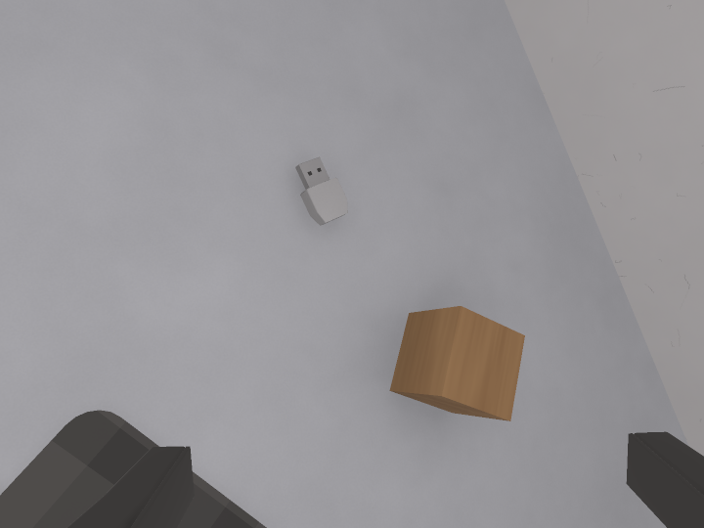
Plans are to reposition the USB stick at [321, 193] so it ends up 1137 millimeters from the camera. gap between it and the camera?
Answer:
233 millimeters
